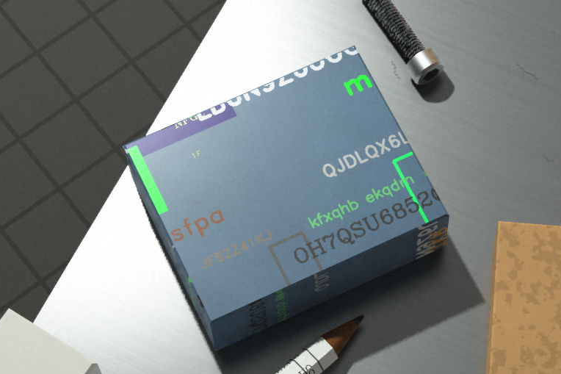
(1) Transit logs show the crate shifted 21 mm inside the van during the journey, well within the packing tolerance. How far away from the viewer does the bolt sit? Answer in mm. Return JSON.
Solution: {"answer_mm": 616}
